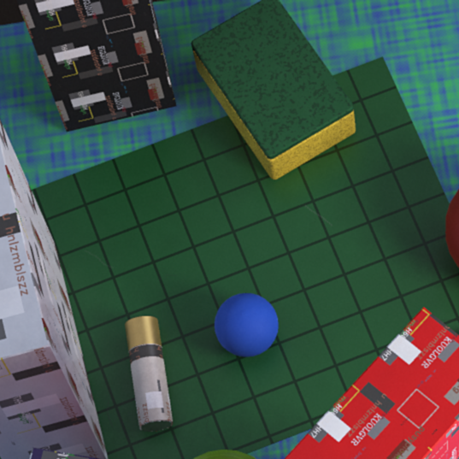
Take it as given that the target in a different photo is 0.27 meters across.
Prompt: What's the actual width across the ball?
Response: roughly 0.04 meters

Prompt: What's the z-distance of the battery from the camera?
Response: roughly 1.36 meters

